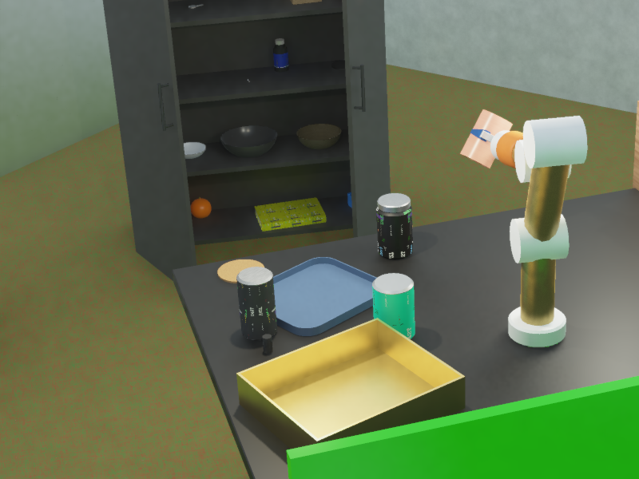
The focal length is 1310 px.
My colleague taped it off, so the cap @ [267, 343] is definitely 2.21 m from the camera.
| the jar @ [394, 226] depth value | 2.46 m |
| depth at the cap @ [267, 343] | 2.21 m |
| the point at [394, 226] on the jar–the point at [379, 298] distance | 0.3 m |
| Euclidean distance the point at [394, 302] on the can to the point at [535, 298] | 0.23 m |
